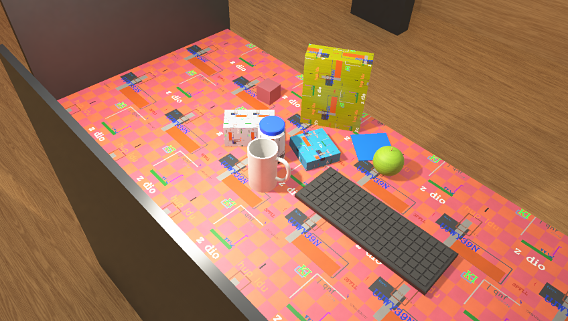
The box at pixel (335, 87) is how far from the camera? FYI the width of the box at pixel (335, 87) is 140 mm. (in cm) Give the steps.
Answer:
True size = 14.0 cm (given)
Edge pixels: (303, 82), (366, 93)
Size in pixels = √((366 - 303)² + (93 - 82)²) = 64 px
Focal length ≈ 450 px
Depth = focal length · true size / size in pixels = 450 · 14.0 / 64 = 98.4 cm
